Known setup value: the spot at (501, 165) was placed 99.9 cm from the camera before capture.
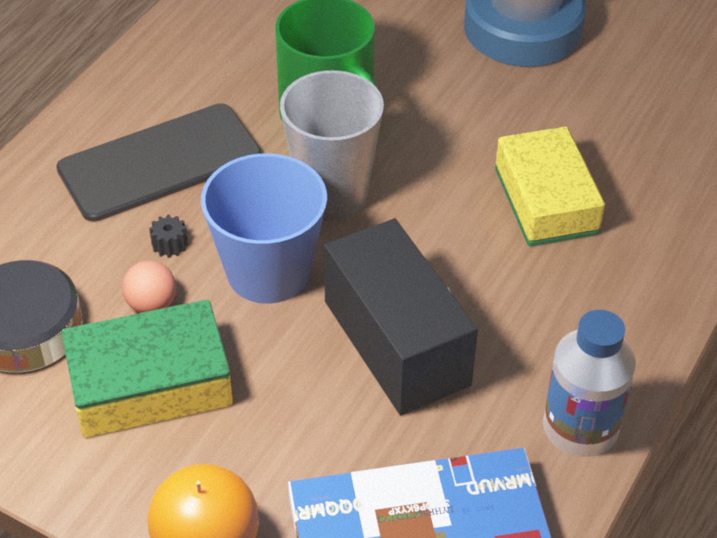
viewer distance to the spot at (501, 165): 99.9 cm
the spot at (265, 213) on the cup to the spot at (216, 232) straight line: 7.2 cm
